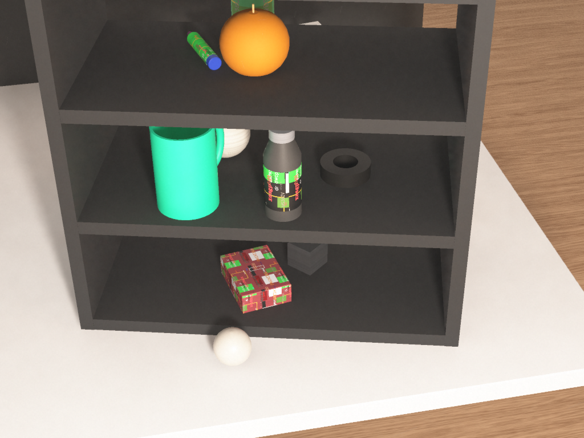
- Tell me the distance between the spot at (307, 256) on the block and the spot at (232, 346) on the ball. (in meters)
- 0.19 meters
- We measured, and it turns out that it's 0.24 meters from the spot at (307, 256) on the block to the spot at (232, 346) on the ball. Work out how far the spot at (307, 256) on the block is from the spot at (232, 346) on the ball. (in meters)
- 0.24 meters
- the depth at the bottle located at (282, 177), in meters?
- 1.51 meters
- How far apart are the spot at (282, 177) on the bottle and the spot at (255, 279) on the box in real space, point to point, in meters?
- 0.25 meters
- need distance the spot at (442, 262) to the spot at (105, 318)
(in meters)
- 0.57 meters
